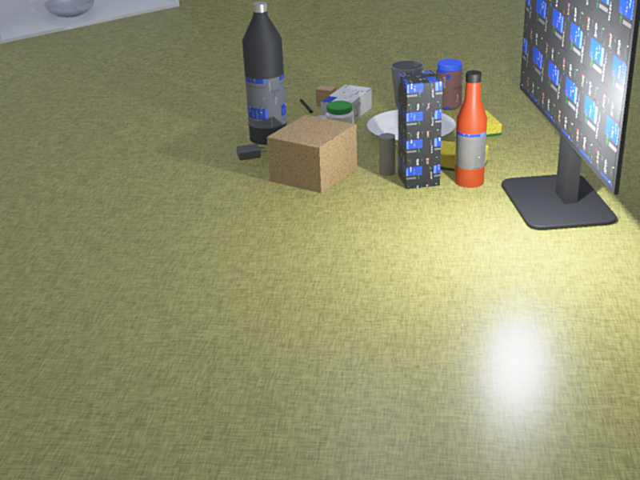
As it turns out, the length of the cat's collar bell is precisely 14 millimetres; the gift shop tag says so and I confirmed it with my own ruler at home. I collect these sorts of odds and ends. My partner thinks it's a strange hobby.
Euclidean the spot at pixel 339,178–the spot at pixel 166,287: 511 millimetres
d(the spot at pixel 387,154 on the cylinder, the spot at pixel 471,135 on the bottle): 187 millimetres
